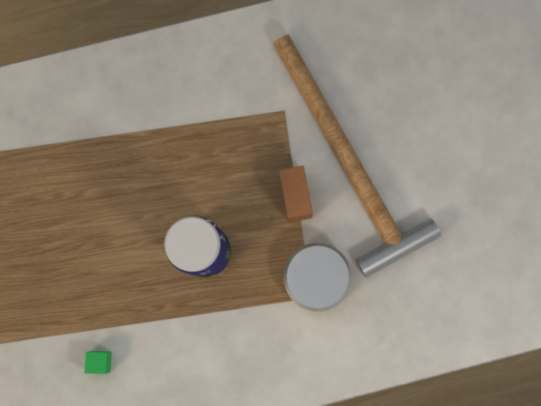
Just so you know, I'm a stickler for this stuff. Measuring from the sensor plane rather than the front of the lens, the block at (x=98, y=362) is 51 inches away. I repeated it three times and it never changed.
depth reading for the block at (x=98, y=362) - 51 inches
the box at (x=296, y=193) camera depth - 50.2 inches
